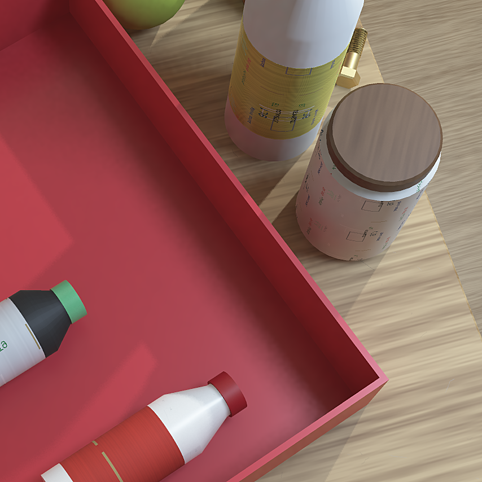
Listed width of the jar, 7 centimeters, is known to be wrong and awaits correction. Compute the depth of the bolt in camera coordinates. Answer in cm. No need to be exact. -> 96
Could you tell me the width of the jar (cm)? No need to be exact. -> 8
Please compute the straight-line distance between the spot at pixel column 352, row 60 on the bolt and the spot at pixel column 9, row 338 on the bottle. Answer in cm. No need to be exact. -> 36
